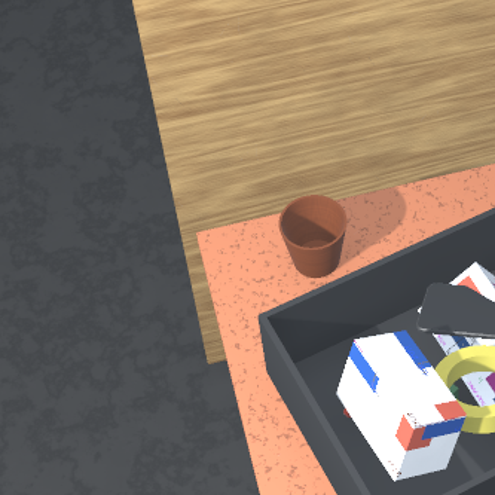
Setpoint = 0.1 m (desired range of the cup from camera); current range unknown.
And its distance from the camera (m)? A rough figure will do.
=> 2.1 m
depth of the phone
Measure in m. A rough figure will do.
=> 2 m
